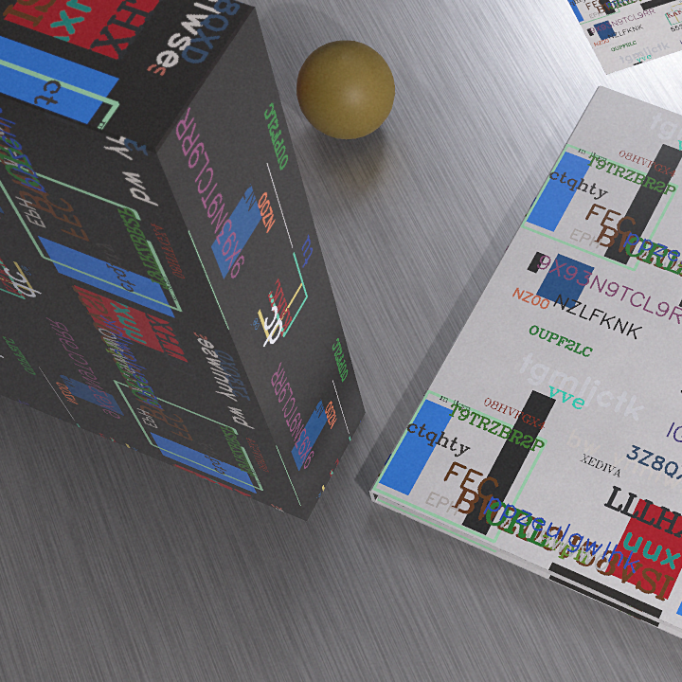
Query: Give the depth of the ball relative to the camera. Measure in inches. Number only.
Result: 29
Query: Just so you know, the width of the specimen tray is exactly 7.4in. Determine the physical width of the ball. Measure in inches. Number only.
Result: 1.9
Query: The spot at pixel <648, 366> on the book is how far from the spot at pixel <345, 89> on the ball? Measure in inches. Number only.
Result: 7.8
